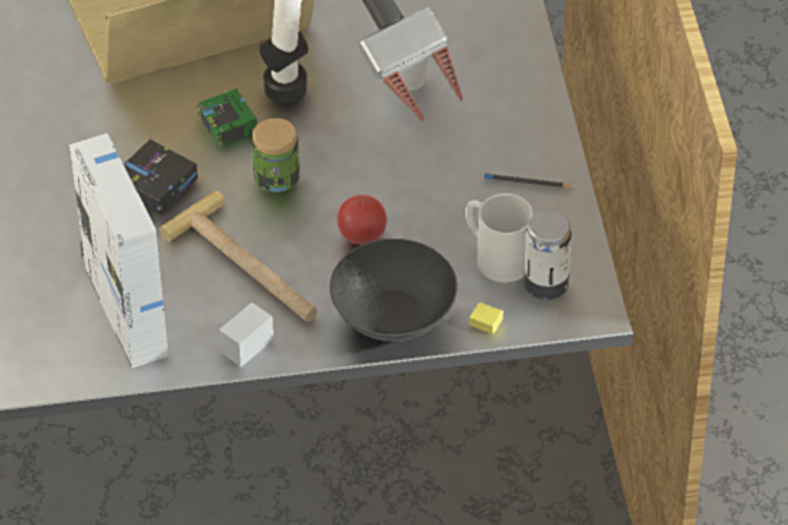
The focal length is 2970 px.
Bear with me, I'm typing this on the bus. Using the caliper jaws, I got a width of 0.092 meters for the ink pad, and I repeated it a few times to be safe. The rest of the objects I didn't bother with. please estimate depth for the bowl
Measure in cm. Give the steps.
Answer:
Physical size ≈ 18.6 cm
Endpoints: (330, 289), (456, 289)
Size in pixels = 456 − 330 = 126 px
Distance from the camera = focal length × physical size ÷ size in pixels = 2970 × 18.6 ÷ 126 = 438.4 cm
